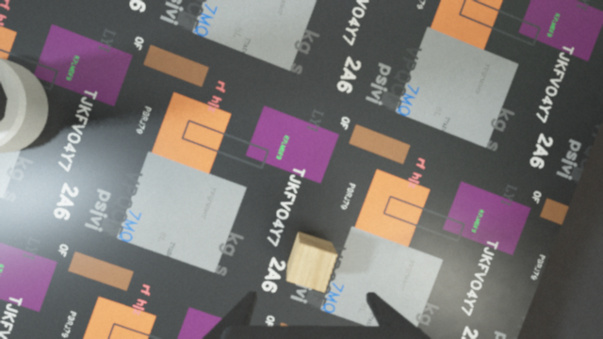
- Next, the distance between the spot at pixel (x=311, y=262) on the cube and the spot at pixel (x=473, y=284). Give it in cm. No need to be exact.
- 18 centimeters
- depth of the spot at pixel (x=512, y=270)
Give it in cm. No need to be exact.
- 26 centimeters
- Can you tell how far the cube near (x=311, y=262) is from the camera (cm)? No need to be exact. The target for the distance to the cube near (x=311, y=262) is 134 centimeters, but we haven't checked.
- 22 centimeters
